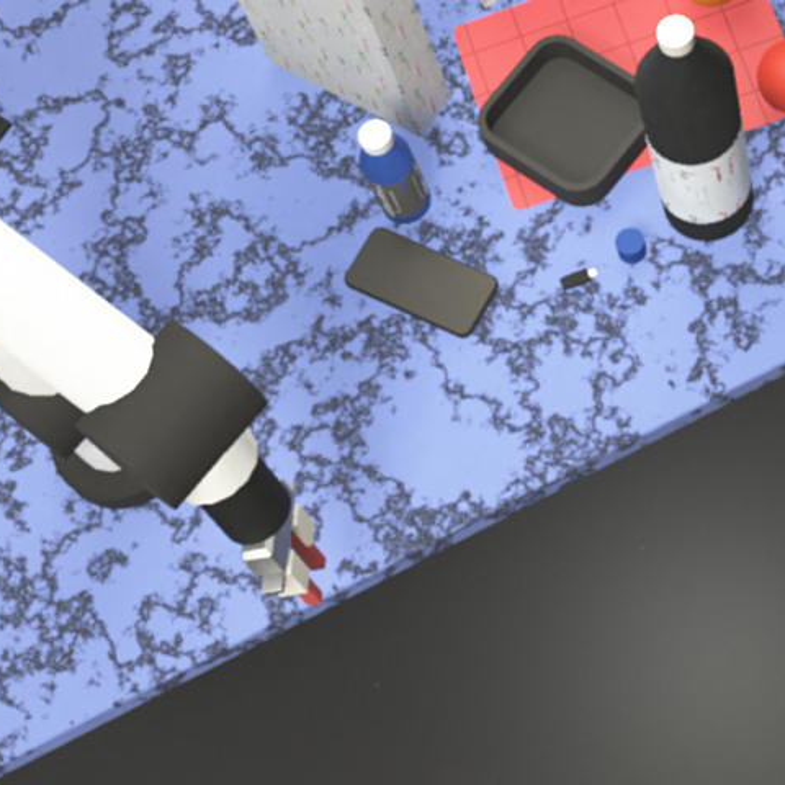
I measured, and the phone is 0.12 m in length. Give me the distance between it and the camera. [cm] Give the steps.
Physical span ≈ 12.0 cm (from the question)
Endpoints: (358, 253), (485, 311)
Span in the image = √((485 − 358)² + (311 − 253)²) = 140 px
Focal length ≈ 2180 px
Depth = focal length × physical span / span in the image = 2180 × 12.0 / 140 = 186.9 cm
